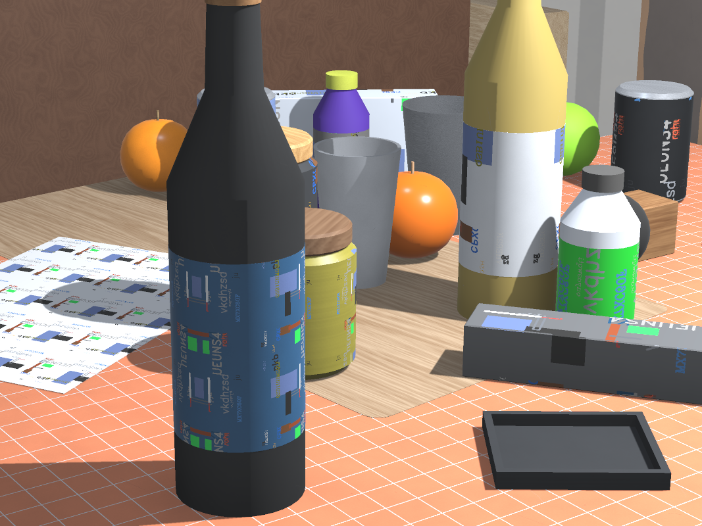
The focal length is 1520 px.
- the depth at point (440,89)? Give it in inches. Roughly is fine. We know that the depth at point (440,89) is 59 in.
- 59 in
